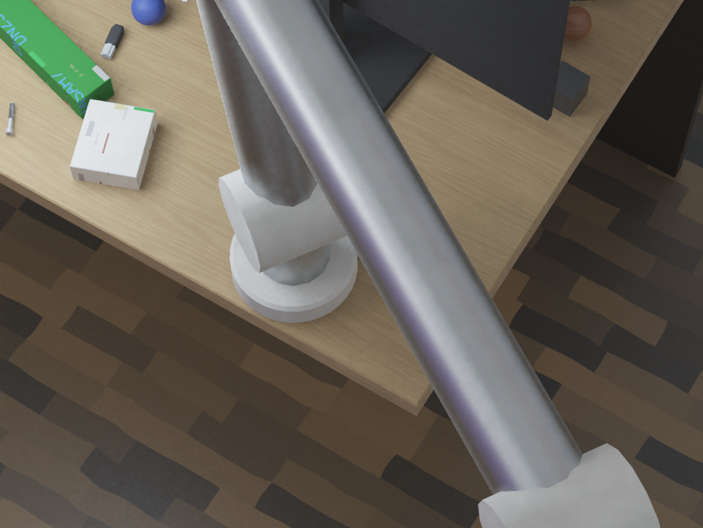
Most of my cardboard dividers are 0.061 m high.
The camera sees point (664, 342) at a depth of 2.8 m.
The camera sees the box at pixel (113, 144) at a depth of 2.13 m.
